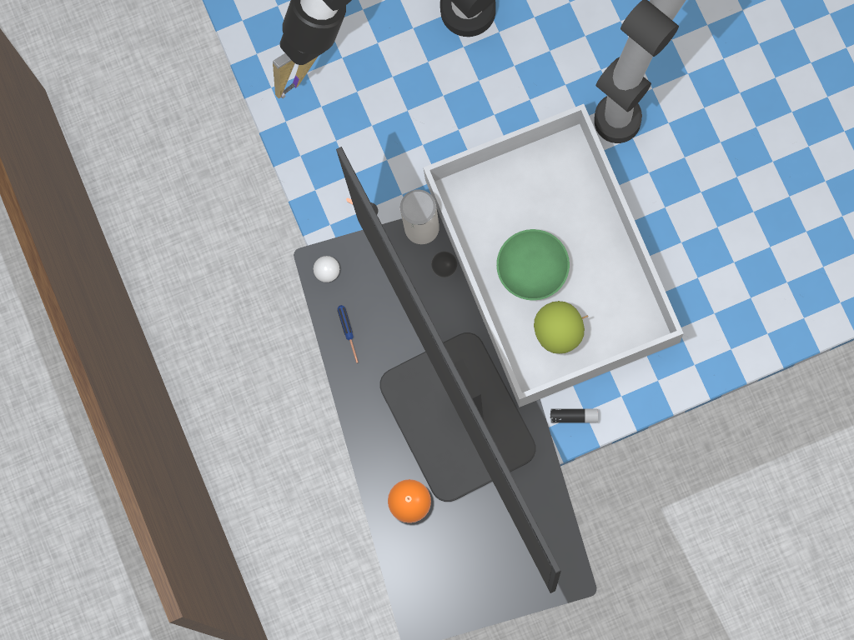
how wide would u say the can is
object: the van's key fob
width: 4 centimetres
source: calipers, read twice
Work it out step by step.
Depth ≈ 302.5 cm
Endpoints: (402, 219), (437, 214)
Size in the image = √((437 - 402)² + (219 - 214)²) = 35 px
Focal length ≈ 2070 px
True size = depth · size in the image / focal length = 302.5 · 35 / 2070 = 5.1 cm
